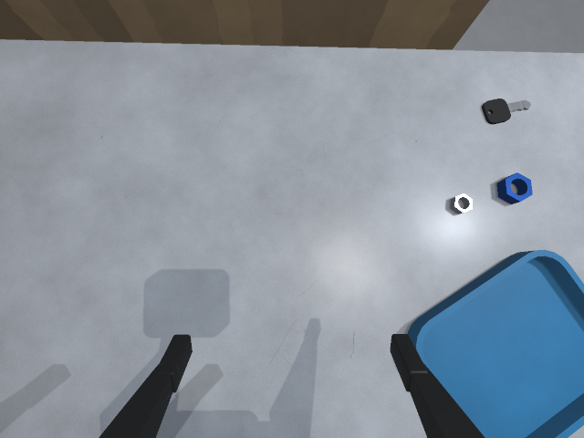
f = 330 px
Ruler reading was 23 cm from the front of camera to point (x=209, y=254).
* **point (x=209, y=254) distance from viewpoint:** 23 cm
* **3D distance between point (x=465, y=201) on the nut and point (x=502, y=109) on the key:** 8 cm
